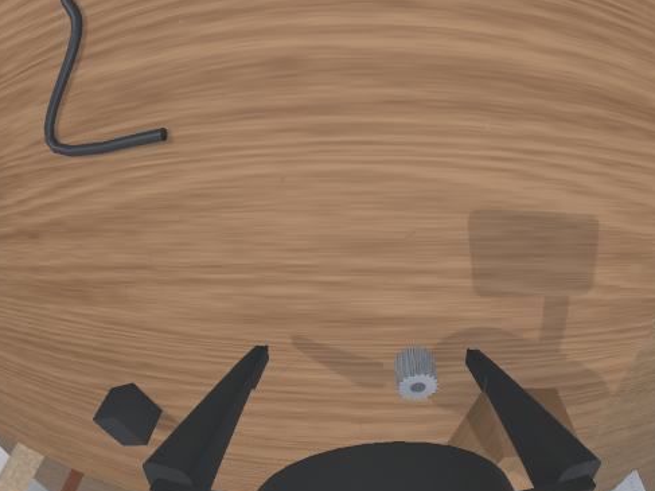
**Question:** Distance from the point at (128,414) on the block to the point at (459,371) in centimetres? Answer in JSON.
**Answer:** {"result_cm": 23.8}

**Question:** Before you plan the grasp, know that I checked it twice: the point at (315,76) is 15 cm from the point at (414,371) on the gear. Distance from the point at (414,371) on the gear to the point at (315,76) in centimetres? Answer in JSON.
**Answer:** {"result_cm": 15}

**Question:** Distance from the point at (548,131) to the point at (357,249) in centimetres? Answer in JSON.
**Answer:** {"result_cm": 10.4}

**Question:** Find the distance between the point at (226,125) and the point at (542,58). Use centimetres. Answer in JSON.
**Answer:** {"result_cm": 13.8}

